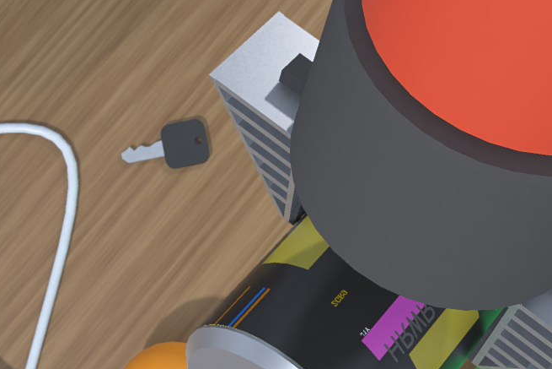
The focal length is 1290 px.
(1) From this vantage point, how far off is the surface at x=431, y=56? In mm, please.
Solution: The camera is 263 mm from the surface at x=431, y=56.
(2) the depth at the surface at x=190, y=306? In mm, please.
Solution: Its depth is about 699 mm.
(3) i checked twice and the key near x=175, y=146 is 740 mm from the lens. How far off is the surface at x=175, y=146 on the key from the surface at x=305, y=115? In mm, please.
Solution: Straight line: 409 mm.
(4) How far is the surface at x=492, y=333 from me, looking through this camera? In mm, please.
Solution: That's 380 mm.
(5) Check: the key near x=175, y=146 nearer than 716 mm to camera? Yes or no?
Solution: No
